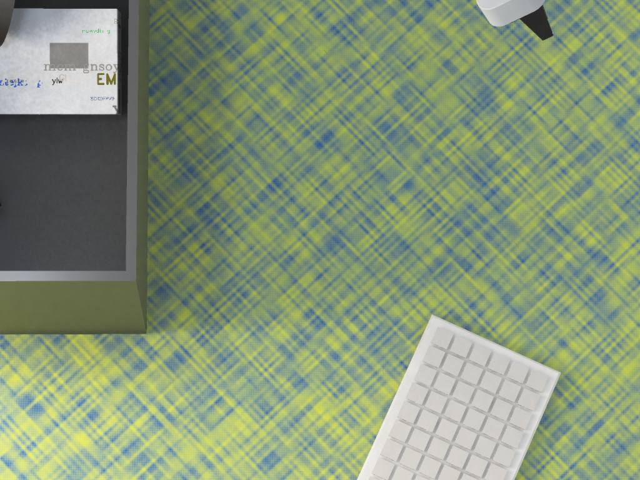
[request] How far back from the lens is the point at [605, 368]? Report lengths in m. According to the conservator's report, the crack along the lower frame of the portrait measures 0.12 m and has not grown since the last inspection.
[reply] 2.06
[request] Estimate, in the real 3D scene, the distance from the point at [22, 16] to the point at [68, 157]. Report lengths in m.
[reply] 0.14
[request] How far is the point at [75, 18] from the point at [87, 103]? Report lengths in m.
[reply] 0.08
